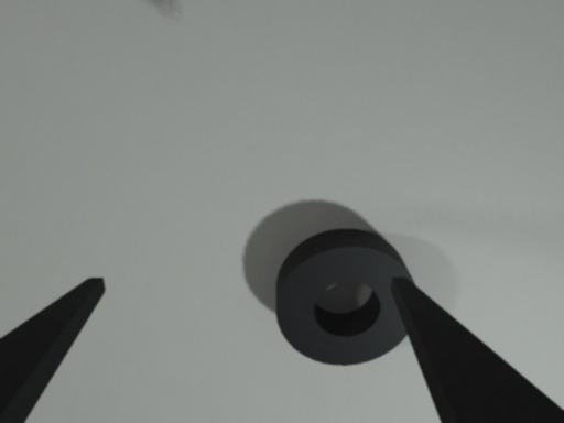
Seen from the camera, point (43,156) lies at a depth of 19.9 centimeters.
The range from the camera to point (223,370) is 24.9 centimeters.
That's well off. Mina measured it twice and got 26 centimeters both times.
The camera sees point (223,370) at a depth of 26 centimeters.
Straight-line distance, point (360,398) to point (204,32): 22.3 centimeters.
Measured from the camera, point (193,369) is 25.9 centimeters away.
